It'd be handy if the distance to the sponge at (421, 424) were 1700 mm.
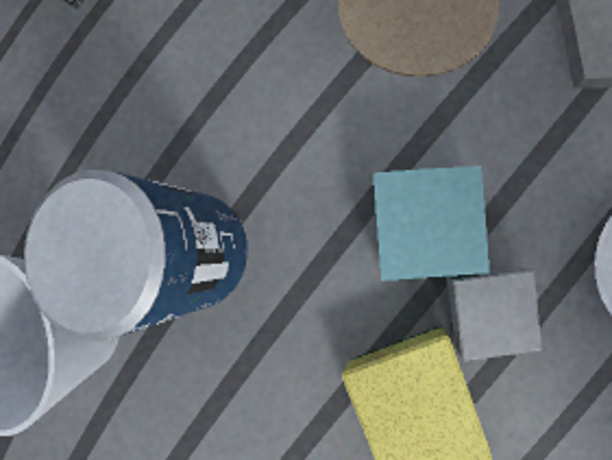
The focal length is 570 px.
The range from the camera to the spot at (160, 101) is 333 mm.
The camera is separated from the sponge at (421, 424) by 266 mm.
